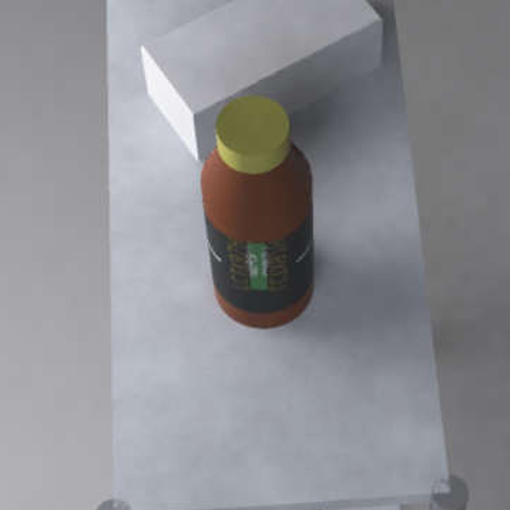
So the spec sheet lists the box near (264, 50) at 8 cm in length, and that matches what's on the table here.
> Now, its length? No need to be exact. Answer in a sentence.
The span of the box near (264, 50) along its longest direction is 8 cm.
